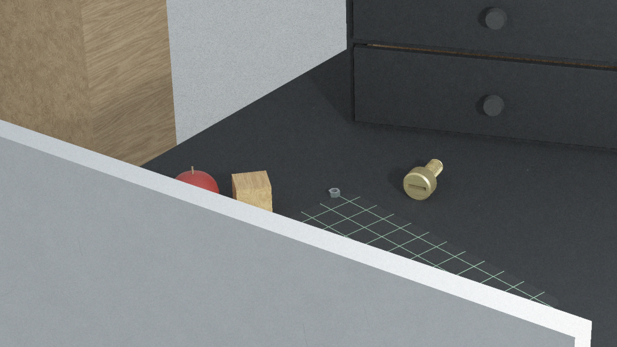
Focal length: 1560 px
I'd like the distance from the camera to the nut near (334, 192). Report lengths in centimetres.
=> 194.5
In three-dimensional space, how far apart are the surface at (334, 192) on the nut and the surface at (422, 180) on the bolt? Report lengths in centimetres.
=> 11.2
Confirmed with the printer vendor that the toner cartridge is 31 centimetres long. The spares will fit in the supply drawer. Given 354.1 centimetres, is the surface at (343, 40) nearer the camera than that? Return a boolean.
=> False
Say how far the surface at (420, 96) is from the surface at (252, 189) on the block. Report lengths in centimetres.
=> 30.9
